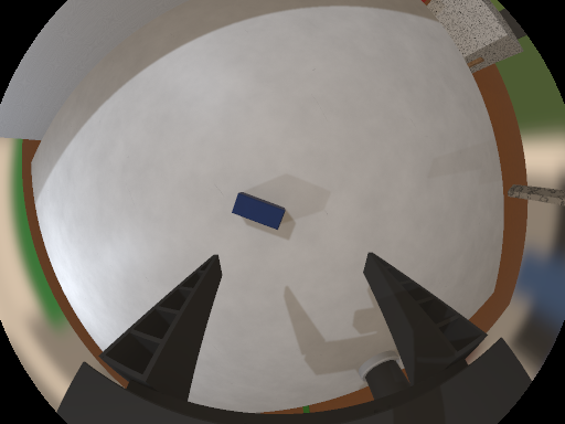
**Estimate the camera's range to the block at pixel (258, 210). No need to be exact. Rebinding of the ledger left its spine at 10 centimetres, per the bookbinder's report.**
19 centimetres

